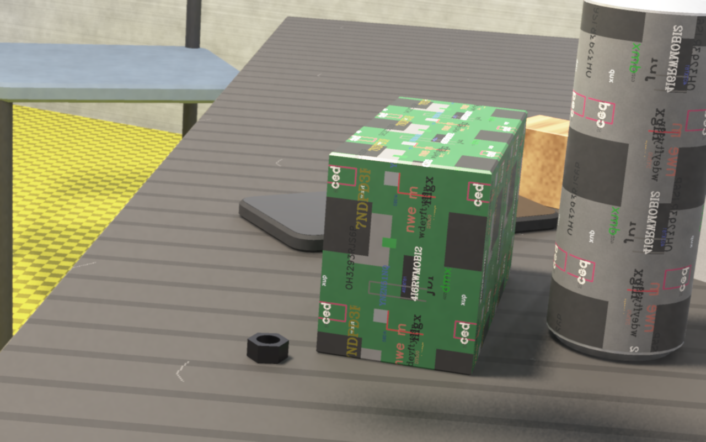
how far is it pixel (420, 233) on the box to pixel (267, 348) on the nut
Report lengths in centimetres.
6.7 cm.
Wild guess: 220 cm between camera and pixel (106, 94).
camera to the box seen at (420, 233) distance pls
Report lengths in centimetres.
45.1 cm.
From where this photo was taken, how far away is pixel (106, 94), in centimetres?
202.8 cm.
